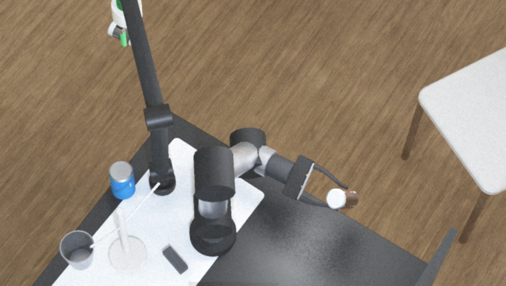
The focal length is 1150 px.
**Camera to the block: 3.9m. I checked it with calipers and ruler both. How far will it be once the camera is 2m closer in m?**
1.9m

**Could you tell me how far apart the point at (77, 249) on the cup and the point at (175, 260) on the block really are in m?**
Approx. 0.3m

